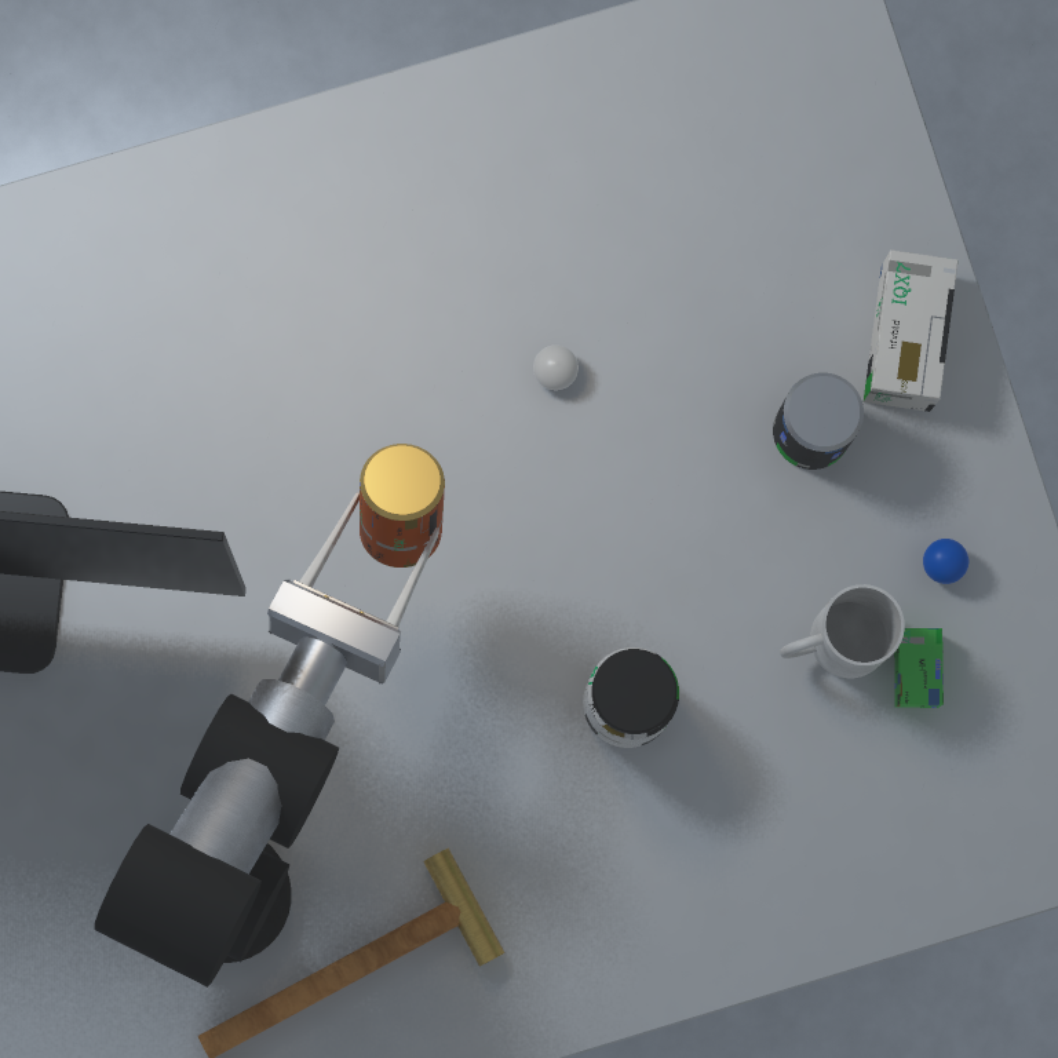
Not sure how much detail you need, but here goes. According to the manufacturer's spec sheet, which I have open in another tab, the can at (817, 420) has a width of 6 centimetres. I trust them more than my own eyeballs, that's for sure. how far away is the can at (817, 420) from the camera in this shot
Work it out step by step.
Real size ≈ 6.0 cm (as stated)
Edges: (783, 402), (853, 440)
Size in the image = √((853 − 783)² + (440 − 402)²) = 80 px
Focal length ≈ 3540 px
Depth = focal length × real size ÷ size in the image = 3540 × 6.0 ÷ 80 = 265.5 cm
